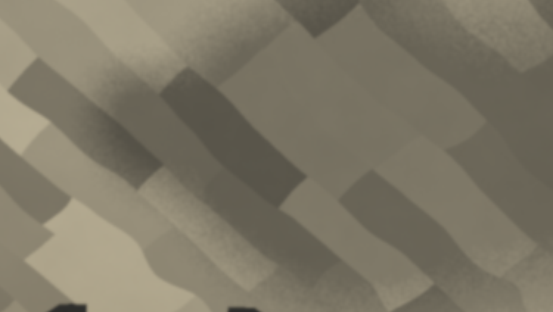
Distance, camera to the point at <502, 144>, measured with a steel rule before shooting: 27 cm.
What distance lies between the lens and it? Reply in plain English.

27 cm, going by the figure you gave.

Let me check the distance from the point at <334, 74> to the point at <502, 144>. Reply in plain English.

Straight line: 5.7 cm.

